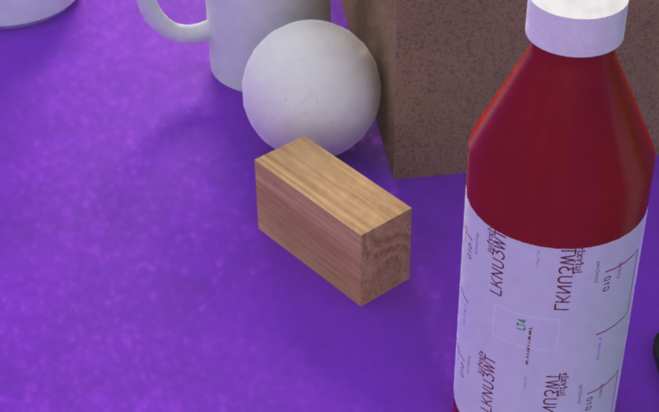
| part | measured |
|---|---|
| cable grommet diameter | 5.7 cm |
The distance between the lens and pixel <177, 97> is 70 cm.
